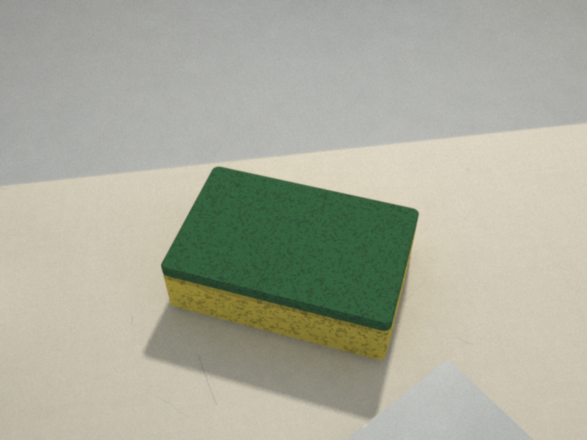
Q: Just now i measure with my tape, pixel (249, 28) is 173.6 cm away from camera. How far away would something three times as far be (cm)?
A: 520.8 cm
